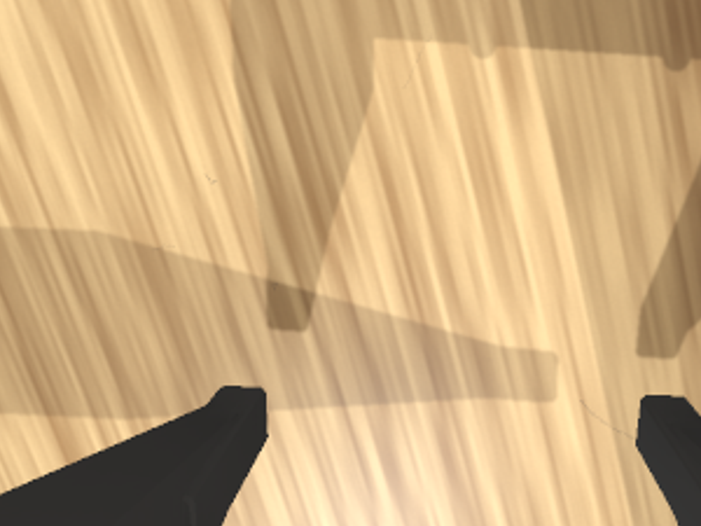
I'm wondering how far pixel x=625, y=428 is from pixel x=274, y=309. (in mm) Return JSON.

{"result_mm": 78}

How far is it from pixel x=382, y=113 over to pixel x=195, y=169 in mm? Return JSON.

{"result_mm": 39}

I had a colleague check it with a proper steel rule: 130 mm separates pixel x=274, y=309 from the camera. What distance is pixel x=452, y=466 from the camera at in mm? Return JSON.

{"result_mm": 130}

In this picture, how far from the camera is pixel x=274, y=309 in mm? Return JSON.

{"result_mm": 130}

